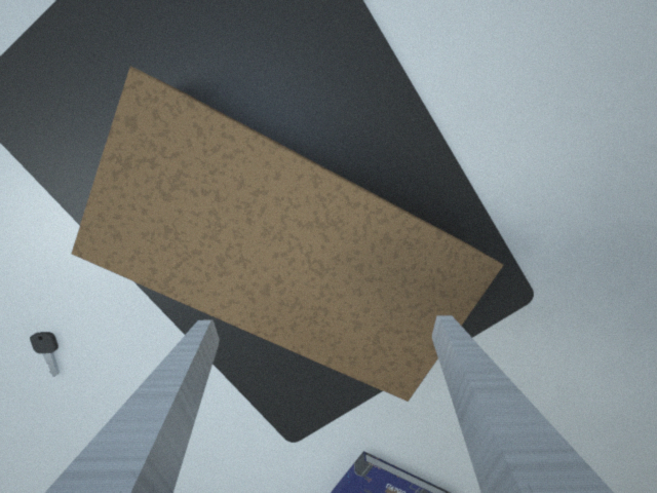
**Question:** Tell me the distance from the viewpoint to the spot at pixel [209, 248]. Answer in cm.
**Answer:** 19.4

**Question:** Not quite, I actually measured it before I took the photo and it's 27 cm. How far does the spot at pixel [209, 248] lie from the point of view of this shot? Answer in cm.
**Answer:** 27

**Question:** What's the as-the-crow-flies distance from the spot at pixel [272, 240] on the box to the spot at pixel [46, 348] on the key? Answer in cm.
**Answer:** 33.4

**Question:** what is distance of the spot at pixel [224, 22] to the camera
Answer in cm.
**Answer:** 28.8

